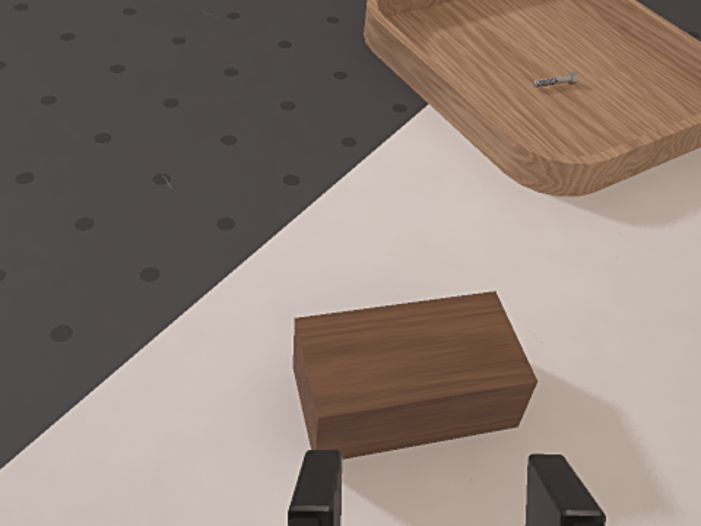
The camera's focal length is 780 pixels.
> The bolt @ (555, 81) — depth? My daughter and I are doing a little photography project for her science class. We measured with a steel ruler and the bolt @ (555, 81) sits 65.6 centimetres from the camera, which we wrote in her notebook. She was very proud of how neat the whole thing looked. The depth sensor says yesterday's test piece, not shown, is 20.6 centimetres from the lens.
65.6 centimetres.
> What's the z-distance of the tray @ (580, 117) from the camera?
About 63.3 centimetres.
